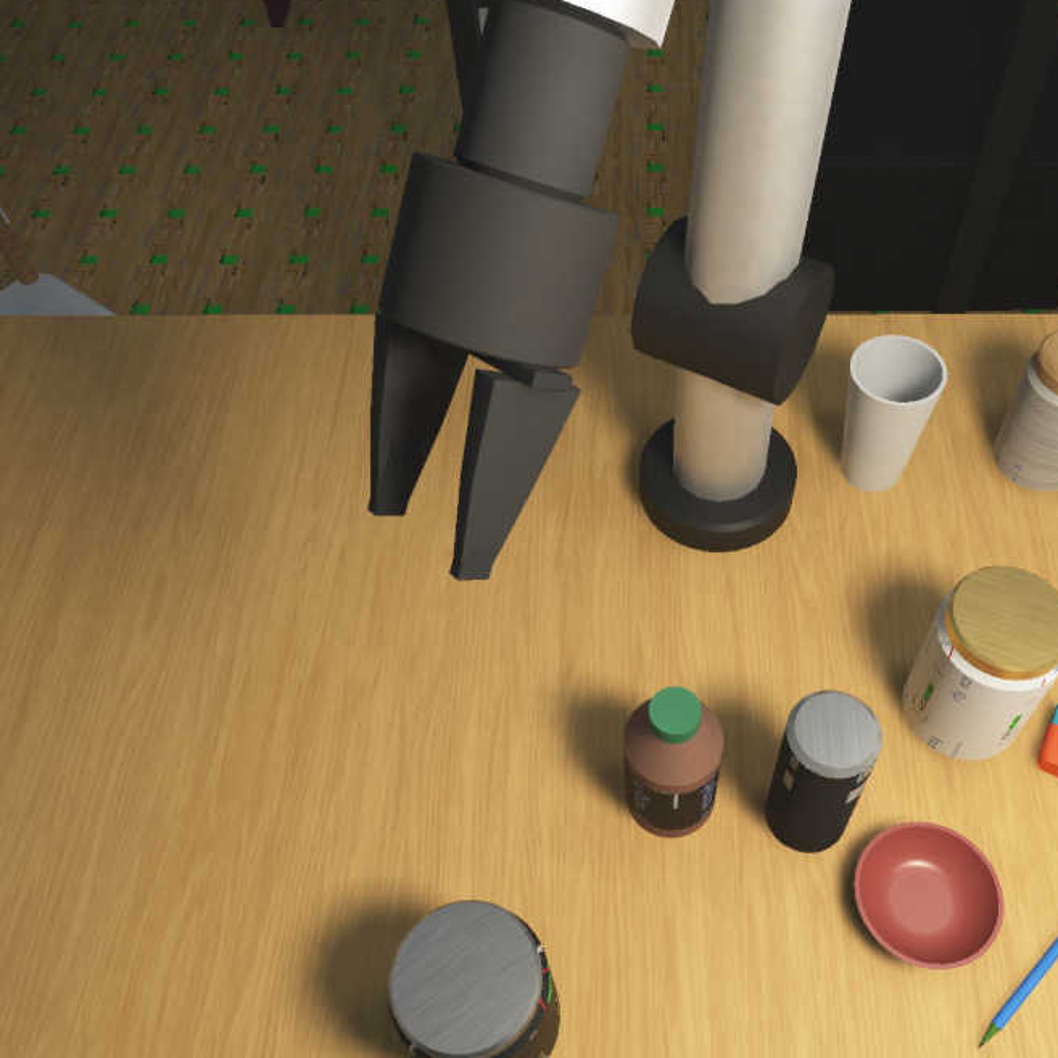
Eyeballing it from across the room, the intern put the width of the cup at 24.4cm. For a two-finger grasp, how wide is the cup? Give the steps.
Distance ≈ 77.7 cm
Opposite edges: (848, 395), (922, 430)
Span in pixels = √((922 − 848)² + (430 − 395)²) = 82 px
Focal length ≈ 1080 px
Real span = distance × span in pixels ÷ focal length = 77.7 × 82 ÷ 1080 = 5.9 cm
